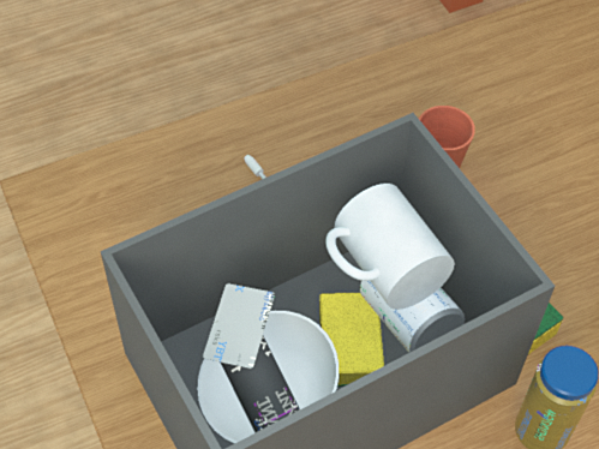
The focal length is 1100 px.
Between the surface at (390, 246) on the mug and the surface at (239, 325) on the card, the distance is 7 inches.
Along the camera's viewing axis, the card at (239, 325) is 45 inches out.
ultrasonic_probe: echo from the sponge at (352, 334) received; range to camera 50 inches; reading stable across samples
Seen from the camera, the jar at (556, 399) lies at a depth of 44 inches.
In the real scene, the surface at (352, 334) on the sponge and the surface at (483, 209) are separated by 9 inches, point to point.
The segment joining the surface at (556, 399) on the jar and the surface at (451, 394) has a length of 5 inches.
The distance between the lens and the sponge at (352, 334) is 50 inches.
